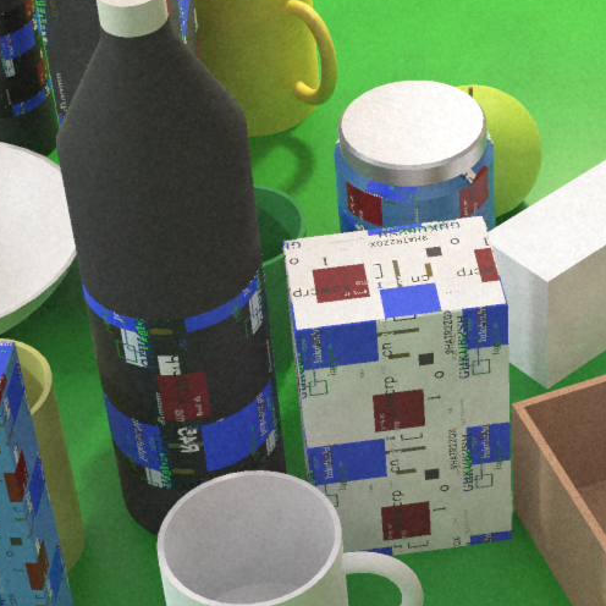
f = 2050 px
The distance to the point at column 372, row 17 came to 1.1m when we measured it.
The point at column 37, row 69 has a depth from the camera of 0.998m.
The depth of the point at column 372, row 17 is 1.1m.
